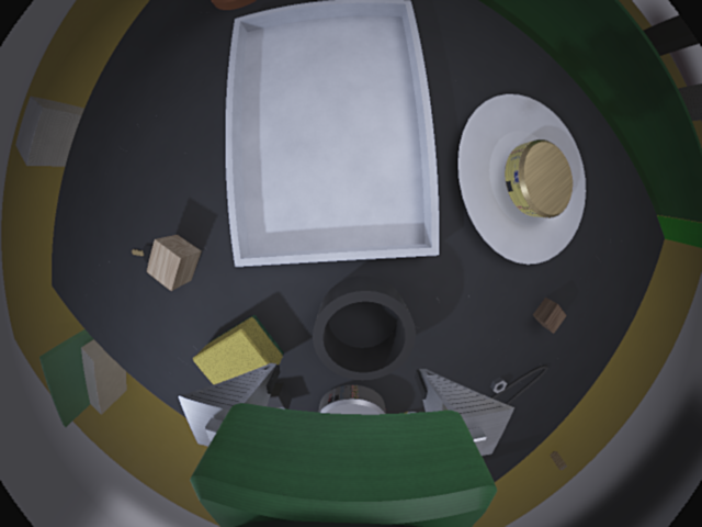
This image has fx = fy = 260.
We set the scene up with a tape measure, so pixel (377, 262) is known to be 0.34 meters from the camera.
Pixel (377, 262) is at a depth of 0.34 meters.
